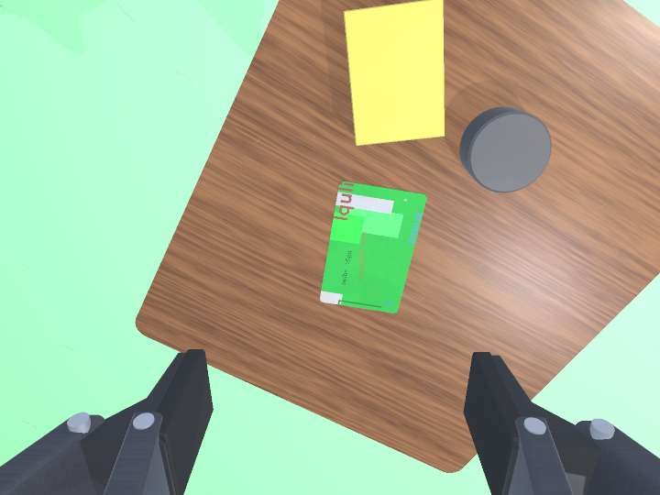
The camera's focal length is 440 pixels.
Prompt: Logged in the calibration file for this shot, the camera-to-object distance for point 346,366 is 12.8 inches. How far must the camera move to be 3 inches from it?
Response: 9.8 inches

